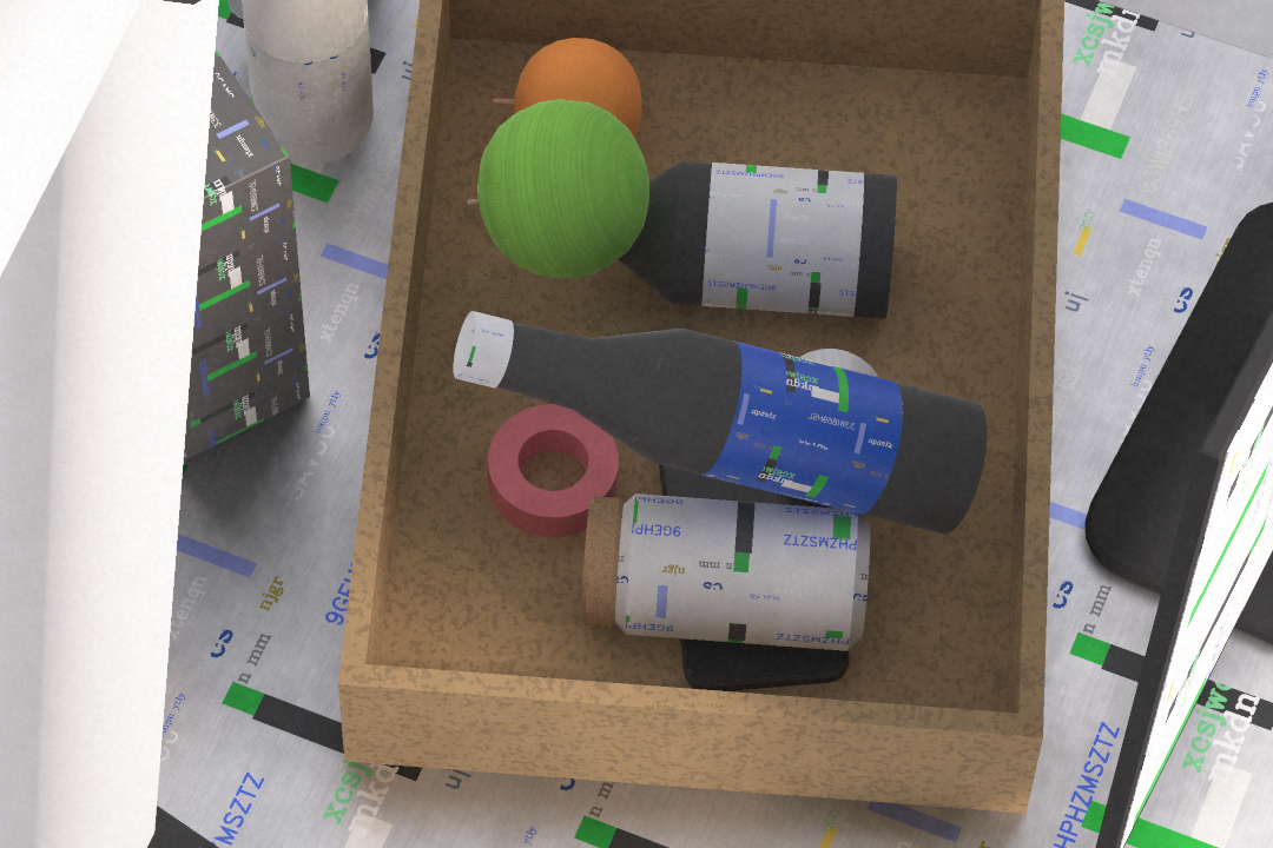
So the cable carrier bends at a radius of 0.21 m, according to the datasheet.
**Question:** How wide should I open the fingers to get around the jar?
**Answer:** About 0.06 m.

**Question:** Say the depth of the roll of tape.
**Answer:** About 2.02 m.

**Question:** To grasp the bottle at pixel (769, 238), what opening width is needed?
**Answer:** About 0.07 m.

